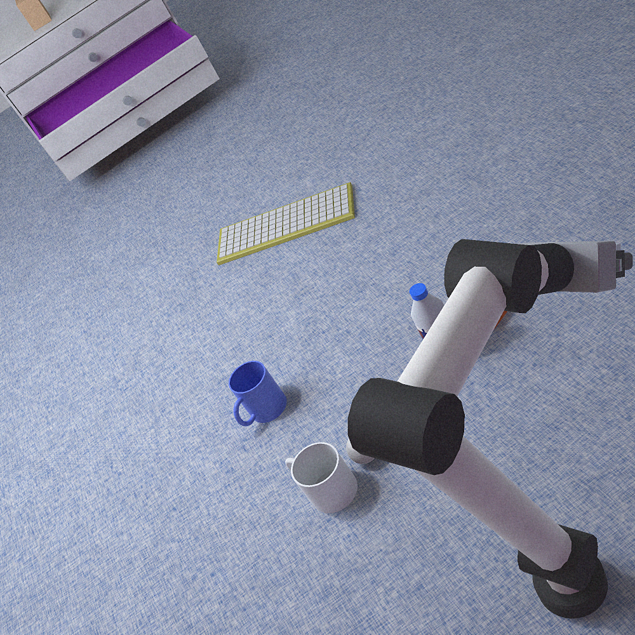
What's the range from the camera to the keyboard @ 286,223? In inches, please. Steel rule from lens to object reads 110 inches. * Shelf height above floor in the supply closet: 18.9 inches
110 inches from the camera.
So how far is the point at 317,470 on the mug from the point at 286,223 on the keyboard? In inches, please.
It comes to 39.8 inches.
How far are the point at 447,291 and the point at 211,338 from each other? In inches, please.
I get 55.3 inches.
